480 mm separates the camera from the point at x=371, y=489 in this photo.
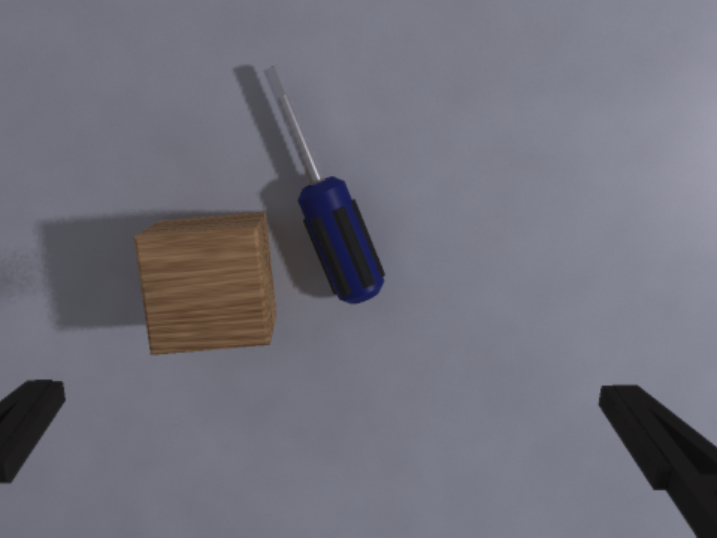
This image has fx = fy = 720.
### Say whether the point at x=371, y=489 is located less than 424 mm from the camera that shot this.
No

